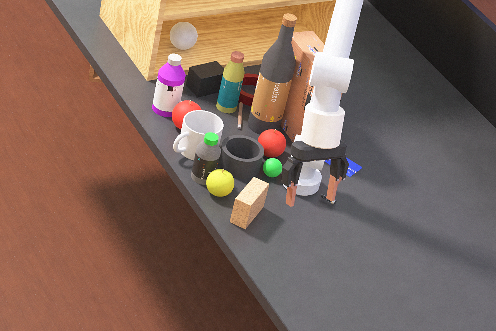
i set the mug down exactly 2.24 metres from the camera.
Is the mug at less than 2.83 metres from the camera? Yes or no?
yes
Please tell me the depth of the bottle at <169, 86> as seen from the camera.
The depth is 2.24 metres.
